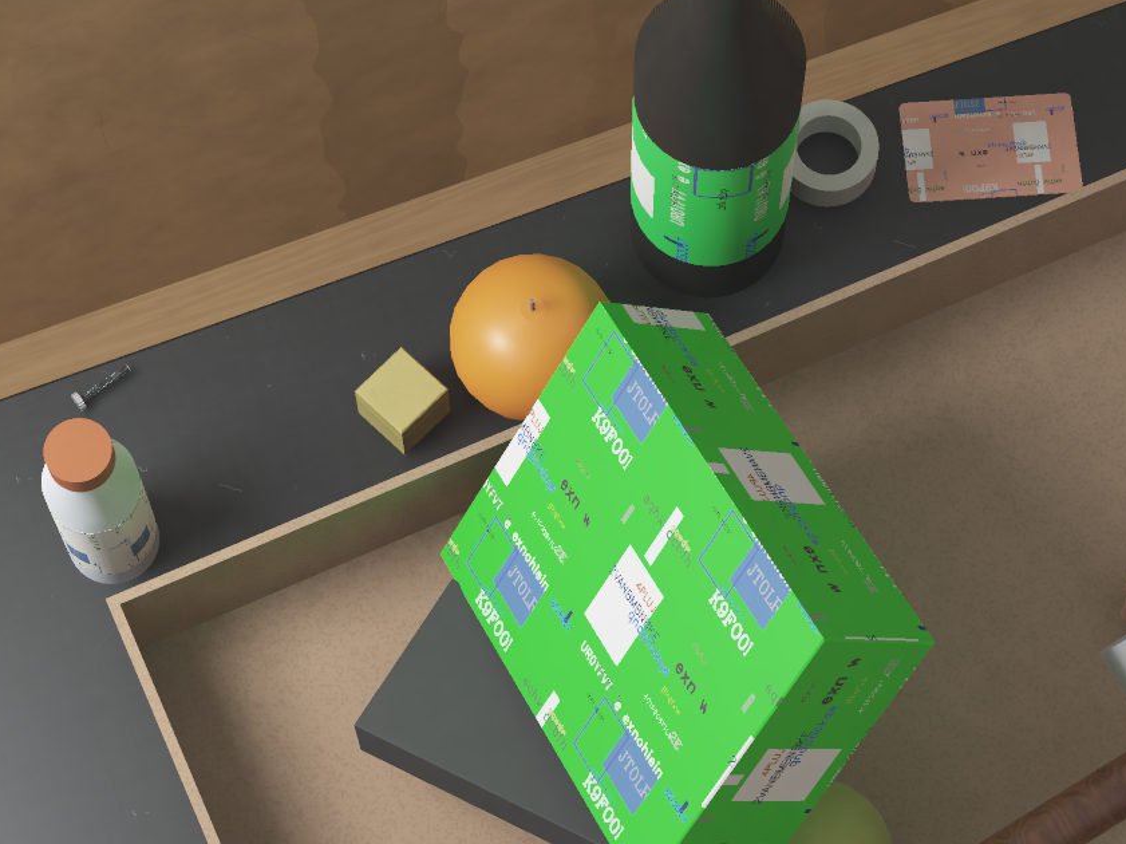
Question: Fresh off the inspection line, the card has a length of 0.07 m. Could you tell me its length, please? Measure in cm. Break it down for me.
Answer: Real size = 7.0 cm (your figure)
So the length is 7.0 cm.
